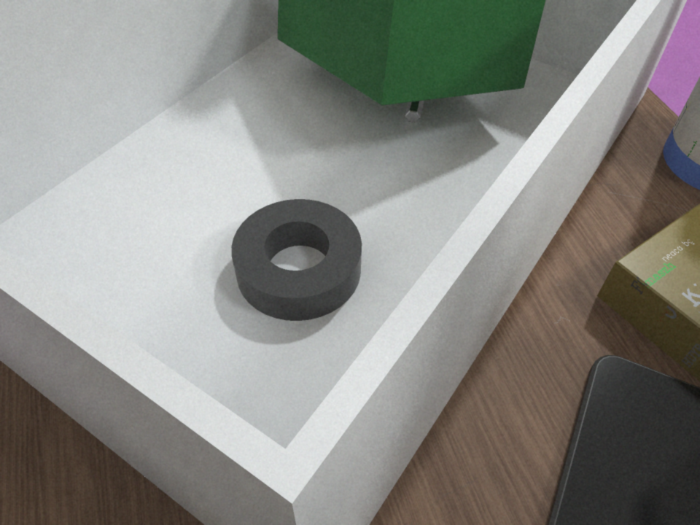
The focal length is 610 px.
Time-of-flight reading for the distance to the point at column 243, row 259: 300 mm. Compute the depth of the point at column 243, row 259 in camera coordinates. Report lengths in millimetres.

300 mm

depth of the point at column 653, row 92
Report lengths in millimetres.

428 mm

